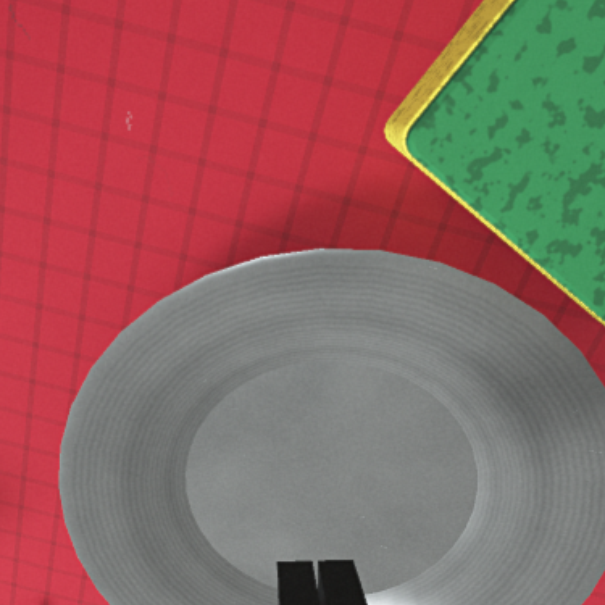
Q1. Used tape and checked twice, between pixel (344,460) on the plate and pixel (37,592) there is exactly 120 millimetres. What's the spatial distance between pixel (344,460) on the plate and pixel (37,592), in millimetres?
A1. 120

